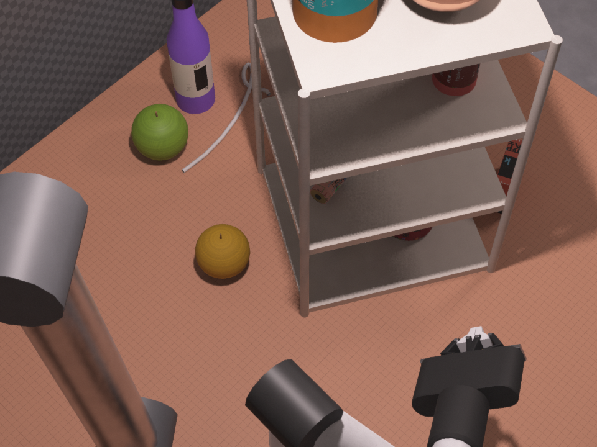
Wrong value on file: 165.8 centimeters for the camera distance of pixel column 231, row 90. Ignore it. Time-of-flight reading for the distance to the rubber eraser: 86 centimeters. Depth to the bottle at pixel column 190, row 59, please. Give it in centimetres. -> 158.5
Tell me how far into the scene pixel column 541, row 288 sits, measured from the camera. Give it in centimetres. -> 153.2
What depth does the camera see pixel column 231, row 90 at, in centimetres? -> 171.6
